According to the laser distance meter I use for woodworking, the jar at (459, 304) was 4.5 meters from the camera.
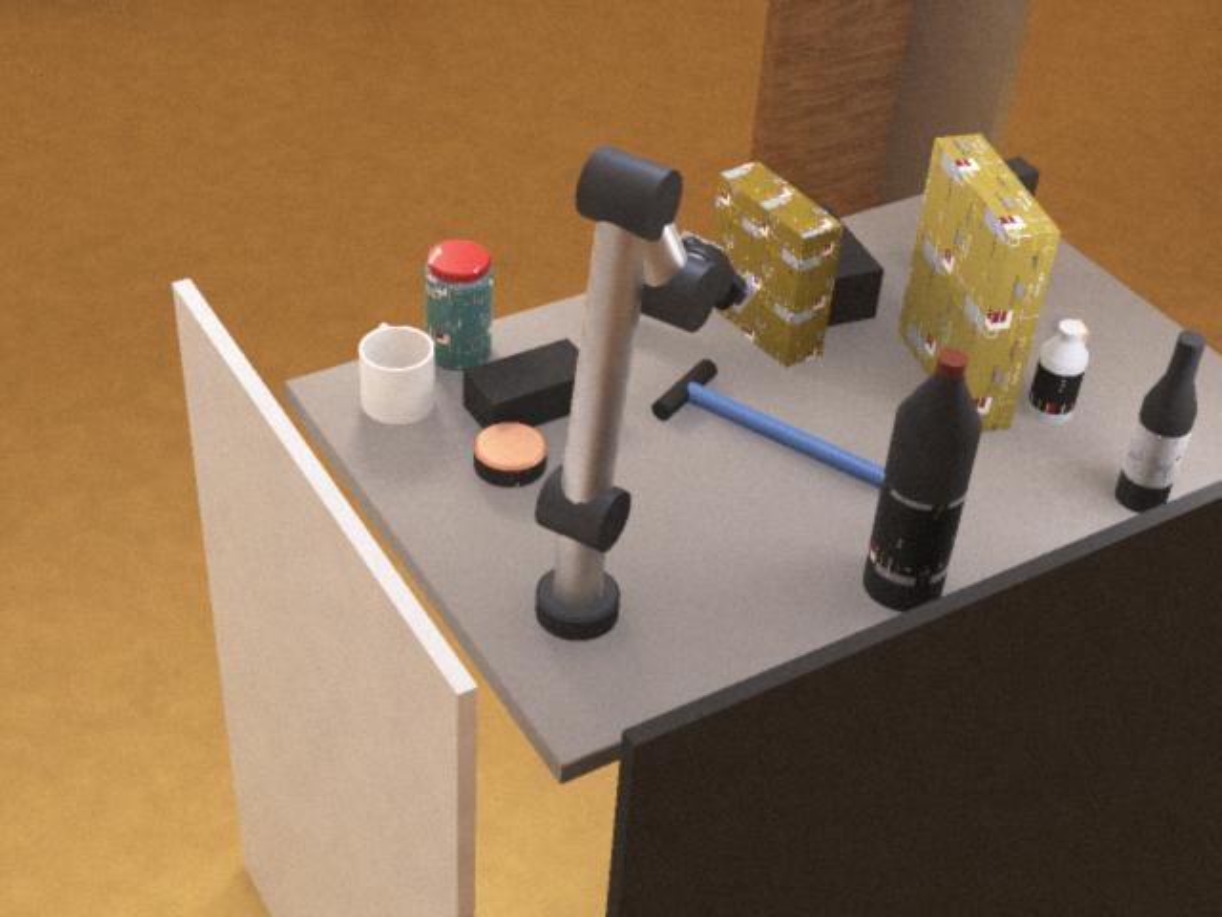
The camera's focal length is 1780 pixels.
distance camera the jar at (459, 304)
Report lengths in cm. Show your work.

Distance = 450.0 cm, as given
No estimate is needed, so the answer is 450.0 cm.
